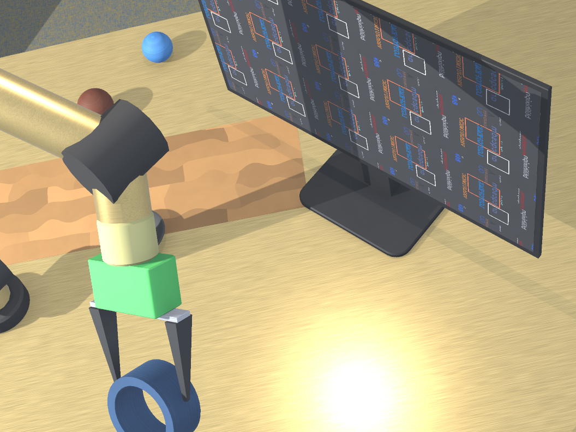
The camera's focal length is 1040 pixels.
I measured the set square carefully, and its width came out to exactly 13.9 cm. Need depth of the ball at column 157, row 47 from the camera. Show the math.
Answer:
Physical size ≈ 5.7 cm
Edge pixels: (142, 47), (172, 47)
Size in pixels = 172 − 142 = 30 px
Distance = focal length × physical size ÷ size in pixels = 1040 × 5.7 ÷ 30 = 197.6 cm
